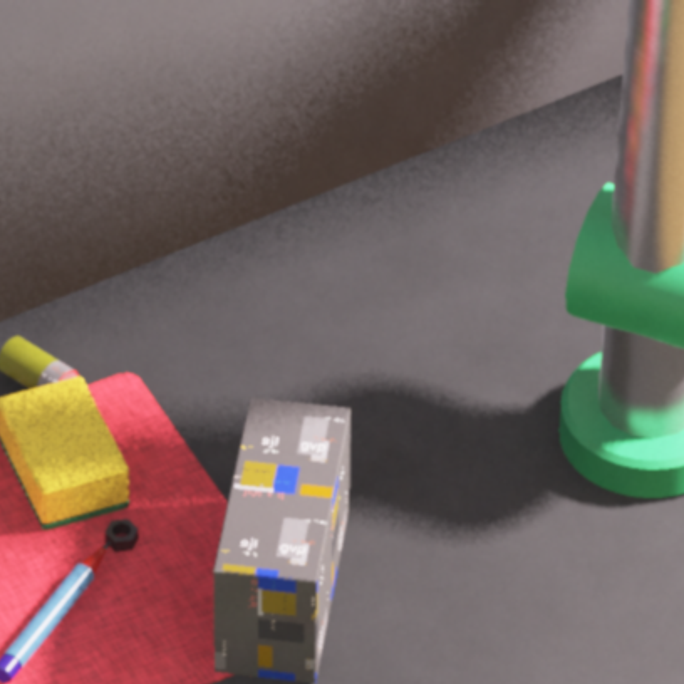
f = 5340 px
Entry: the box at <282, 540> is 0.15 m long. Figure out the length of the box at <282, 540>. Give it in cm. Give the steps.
Real span ≈ 15.0 cm, as given
Answer: 15.0 cm
